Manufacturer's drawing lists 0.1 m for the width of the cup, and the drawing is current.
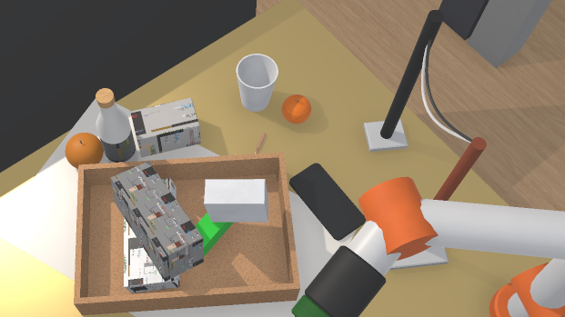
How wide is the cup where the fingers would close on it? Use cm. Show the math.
Actual size ~ 10.0 cm (from the question)
No estimate is needed, so the answer is 10.0 cm.
